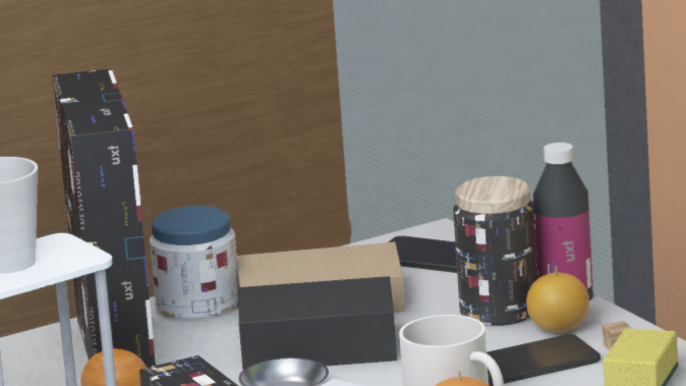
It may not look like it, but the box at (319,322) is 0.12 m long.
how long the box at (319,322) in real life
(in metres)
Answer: 0.12 m
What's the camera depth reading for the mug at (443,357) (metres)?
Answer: 3.08 m
